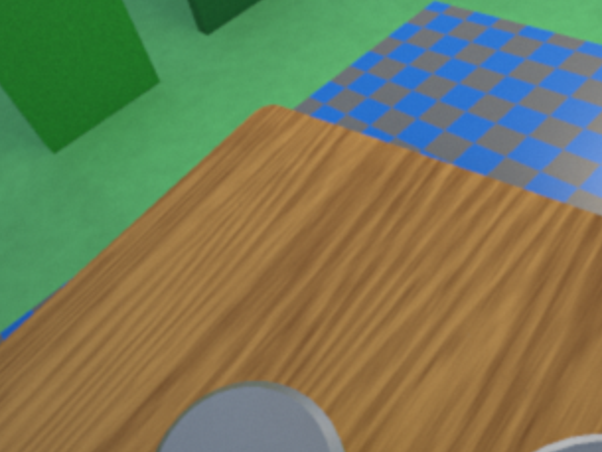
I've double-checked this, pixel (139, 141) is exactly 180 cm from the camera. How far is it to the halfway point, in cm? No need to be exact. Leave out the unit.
90
